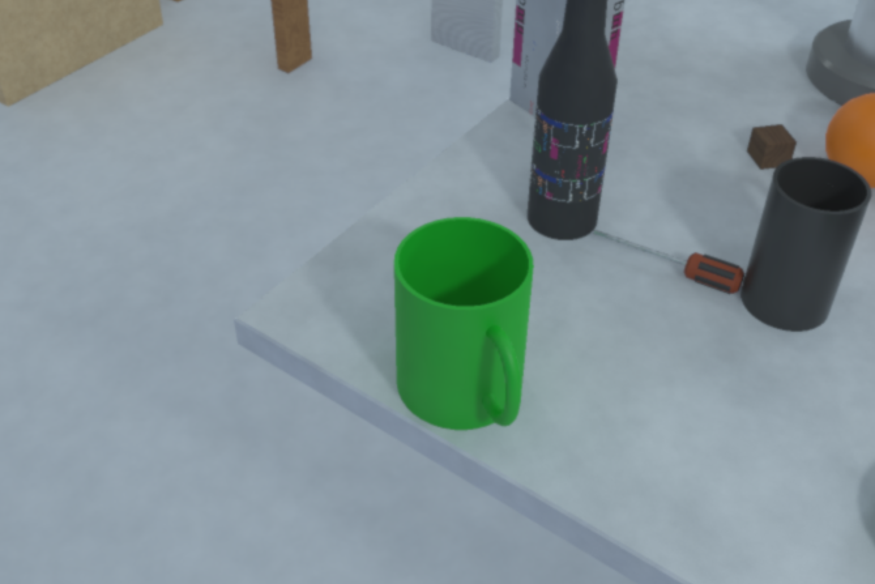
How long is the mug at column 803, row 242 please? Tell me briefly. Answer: About 0.13 m.
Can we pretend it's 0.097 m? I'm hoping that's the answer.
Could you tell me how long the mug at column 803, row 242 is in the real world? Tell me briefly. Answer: Somewhere around 0.13 m.
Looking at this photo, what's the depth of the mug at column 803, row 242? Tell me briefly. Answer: Estimated at 0.718 m.
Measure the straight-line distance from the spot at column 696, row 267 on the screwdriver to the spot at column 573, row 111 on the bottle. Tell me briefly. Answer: Just about 0.157 m.
